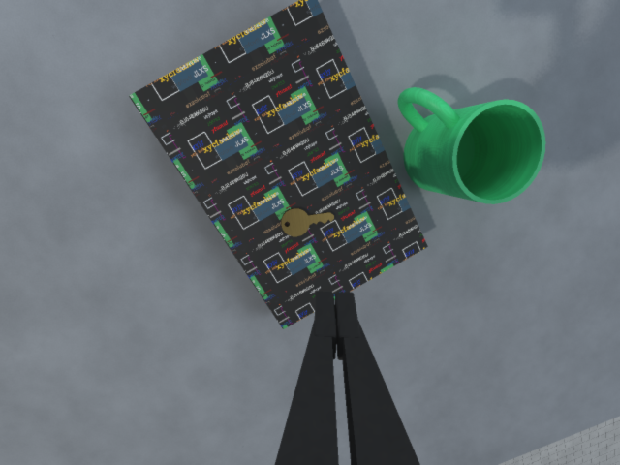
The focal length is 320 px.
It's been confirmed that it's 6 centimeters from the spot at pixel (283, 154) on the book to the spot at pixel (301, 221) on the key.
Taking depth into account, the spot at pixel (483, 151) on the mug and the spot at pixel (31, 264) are 44.6 centimeters apart.
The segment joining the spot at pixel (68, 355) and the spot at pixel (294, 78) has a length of 34.6 centimeters.
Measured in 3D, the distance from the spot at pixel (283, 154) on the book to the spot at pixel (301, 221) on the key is 6 centimeters.
